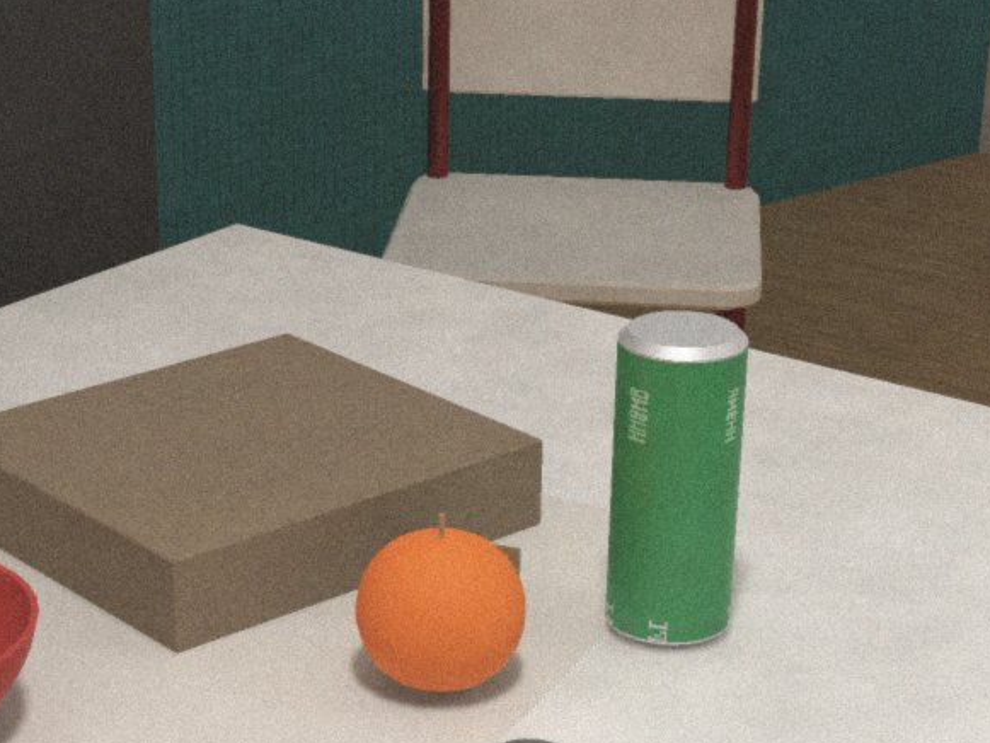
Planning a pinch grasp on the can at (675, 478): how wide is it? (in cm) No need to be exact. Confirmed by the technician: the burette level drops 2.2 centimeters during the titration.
5 centimeters.
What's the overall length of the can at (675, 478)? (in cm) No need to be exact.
14 centimeters.
